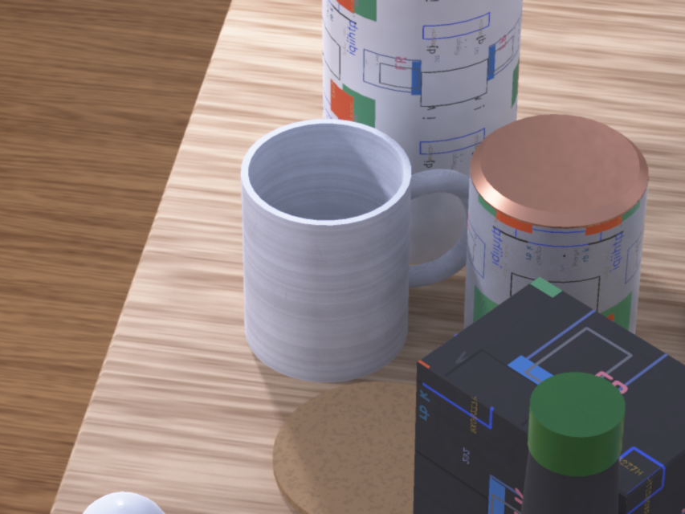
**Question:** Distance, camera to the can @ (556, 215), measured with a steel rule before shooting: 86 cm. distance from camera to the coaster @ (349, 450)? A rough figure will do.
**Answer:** Roughly 89 cm.

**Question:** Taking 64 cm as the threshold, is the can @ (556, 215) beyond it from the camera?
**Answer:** Yep.

